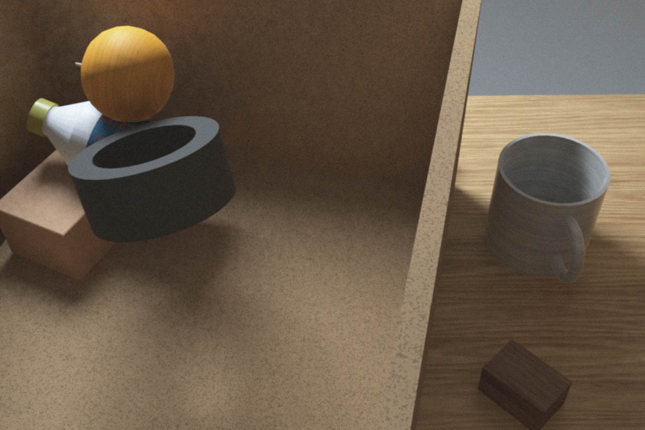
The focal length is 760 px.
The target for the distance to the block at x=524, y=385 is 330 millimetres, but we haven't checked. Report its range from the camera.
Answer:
It's 538 millimetres away.
